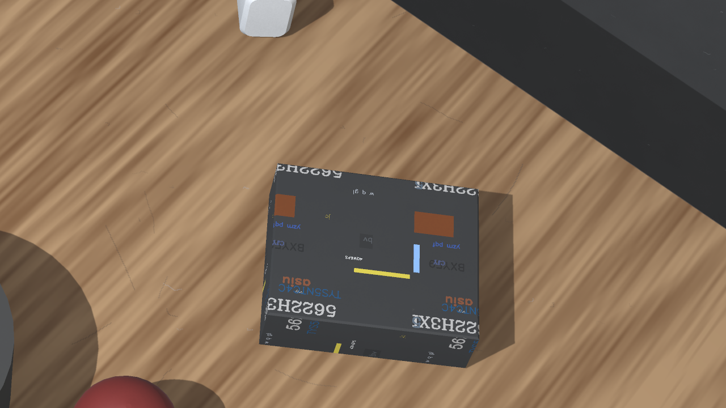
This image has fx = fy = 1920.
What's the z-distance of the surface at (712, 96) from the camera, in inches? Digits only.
51.5

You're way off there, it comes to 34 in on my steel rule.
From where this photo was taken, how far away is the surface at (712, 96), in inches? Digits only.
34

